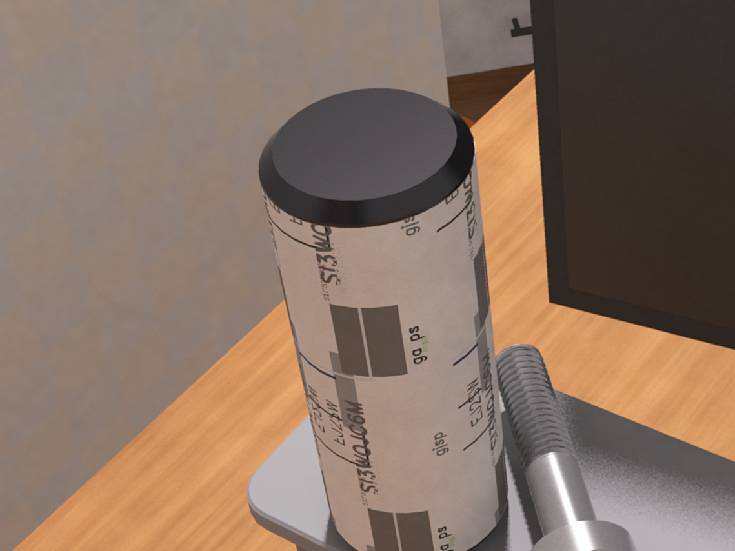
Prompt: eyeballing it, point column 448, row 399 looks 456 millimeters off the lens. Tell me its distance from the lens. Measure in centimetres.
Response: 40.9 centimetres

